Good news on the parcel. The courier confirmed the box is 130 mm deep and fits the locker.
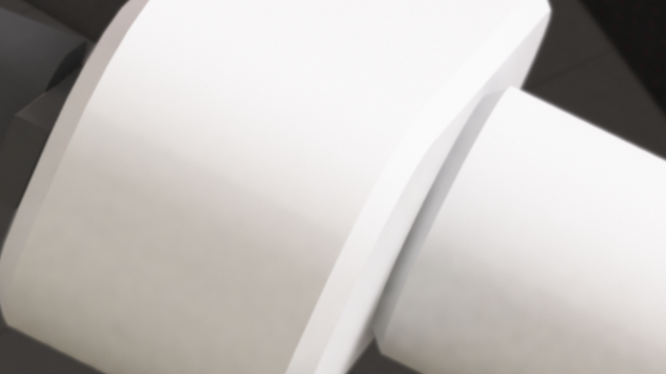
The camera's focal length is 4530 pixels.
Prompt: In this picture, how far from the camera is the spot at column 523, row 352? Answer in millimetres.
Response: About 678 mm.

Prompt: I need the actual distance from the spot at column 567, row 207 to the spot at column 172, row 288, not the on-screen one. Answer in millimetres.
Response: About 71 mm.

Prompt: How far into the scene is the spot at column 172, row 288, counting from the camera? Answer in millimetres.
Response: About 636 mm.

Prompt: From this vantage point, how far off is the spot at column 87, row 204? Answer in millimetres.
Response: About 636 mm.

